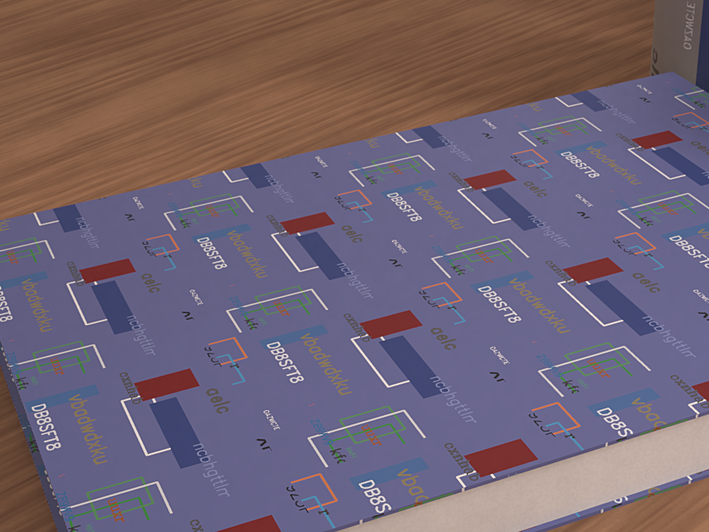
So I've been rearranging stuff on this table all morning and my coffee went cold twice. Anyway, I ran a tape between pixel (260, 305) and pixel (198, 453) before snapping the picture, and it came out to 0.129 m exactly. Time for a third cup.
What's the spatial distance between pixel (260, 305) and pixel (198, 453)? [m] 0.129
